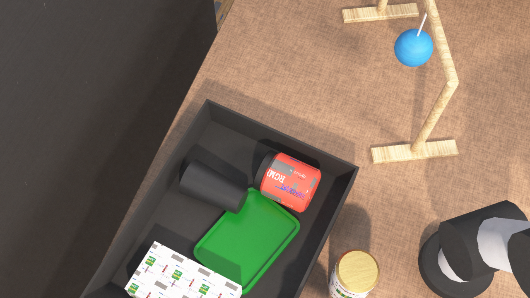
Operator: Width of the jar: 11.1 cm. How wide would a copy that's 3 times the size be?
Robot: 33.3 cm
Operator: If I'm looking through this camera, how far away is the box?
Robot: 95.4 cm
